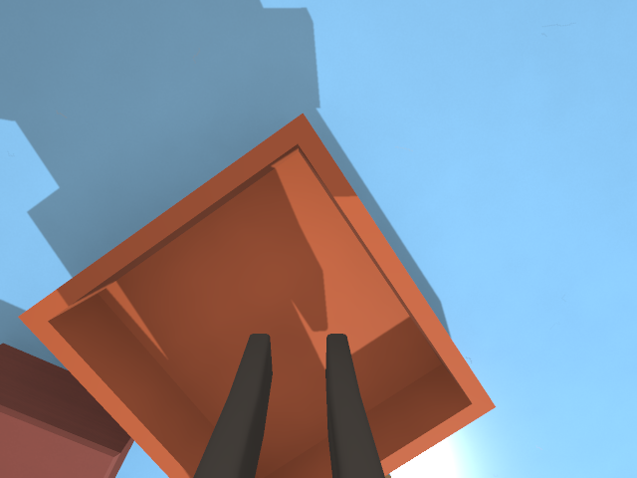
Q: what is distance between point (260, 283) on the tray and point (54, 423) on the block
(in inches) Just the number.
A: 3.6
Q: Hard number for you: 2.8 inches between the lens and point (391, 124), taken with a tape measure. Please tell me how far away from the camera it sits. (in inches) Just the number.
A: 2.8
